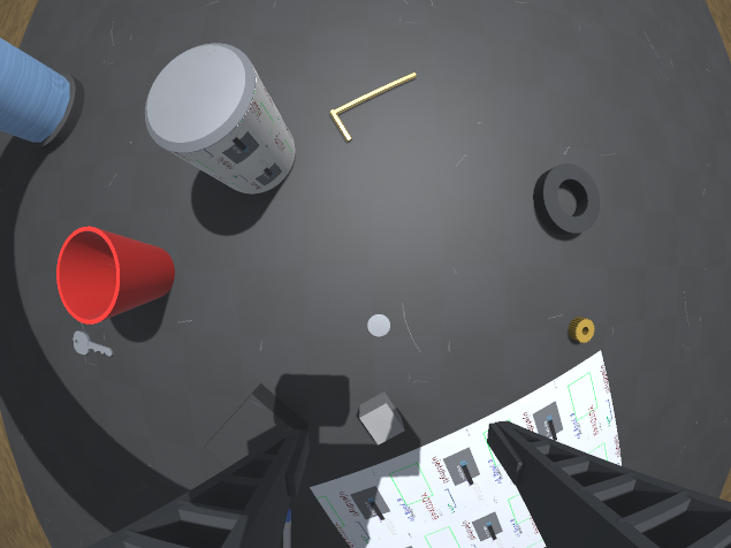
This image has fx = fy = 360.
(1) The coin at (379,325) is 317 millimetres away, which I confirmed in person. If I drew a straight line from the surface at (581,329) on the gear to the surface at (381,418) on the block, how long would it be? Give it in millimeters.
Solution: 212 millimetres
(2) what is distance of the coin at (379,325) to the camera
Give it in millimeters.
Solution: 317 millimetres
